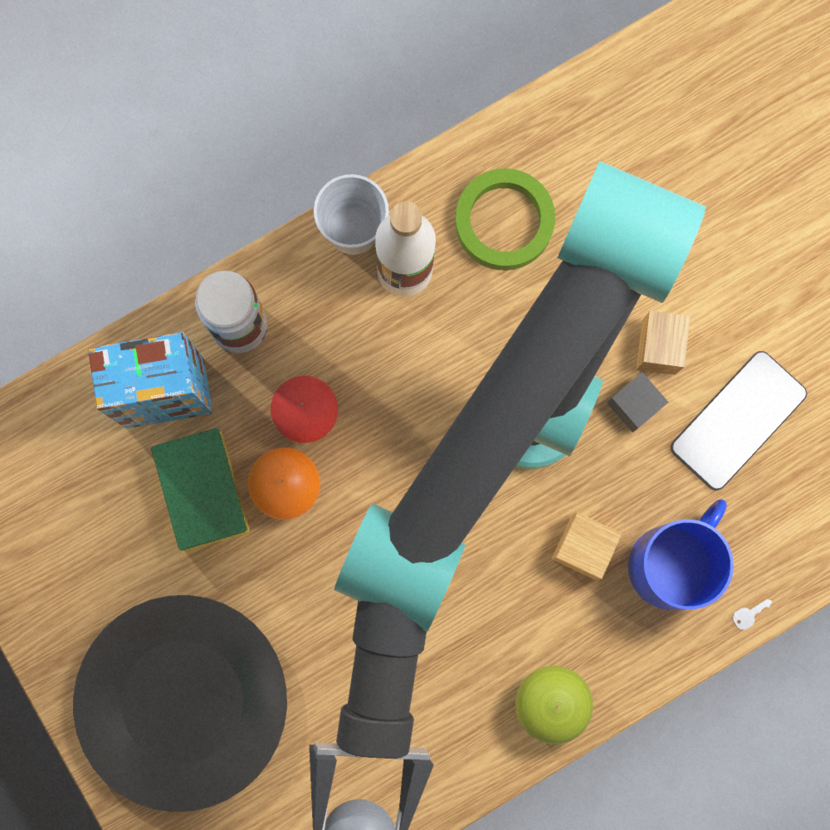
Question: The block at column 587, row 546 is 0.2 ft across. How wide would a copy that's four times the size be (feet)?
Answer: 0.8

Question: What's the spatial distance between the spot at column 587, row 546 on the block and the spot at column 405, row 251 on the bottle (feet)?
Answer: 1.3

